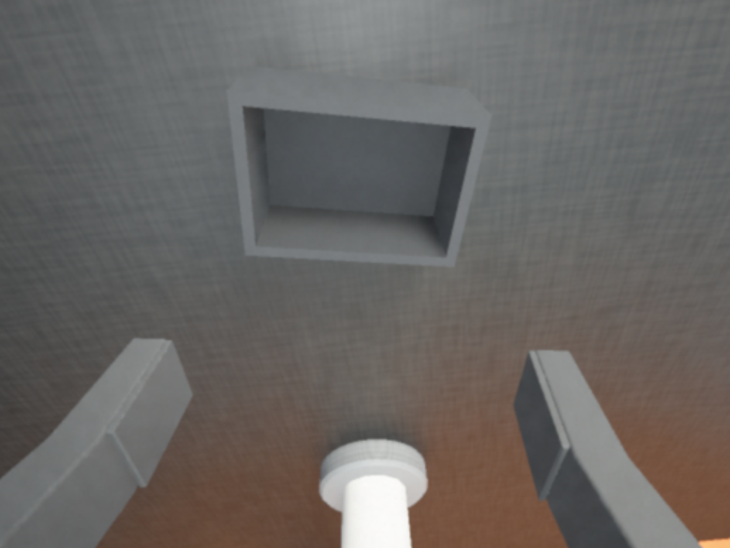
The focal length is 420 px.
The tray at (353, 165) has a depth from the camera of 0.2 metres.
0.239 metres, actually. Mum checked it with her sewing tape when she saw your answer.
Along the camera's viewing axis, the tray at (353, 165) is 0.239 metres out.
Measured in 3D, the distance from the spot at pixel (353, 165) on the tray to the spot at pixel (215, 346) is 0.177 metres.
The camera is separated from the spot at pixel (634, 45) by 0.209 metres.
